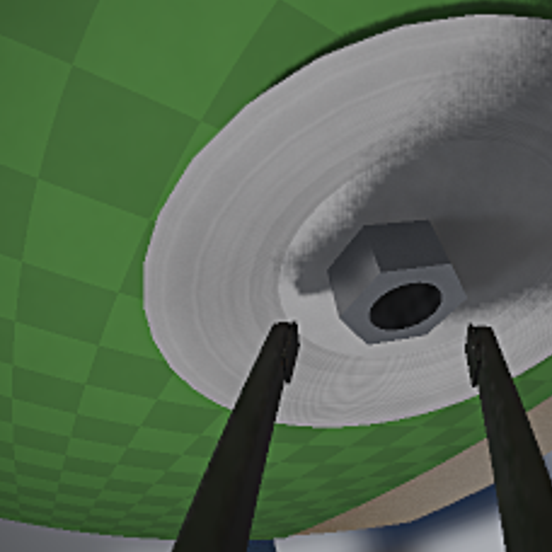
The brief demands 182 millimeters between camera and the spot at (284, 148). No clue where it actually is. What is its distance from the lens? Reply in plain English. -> It's 102 millimeters away.
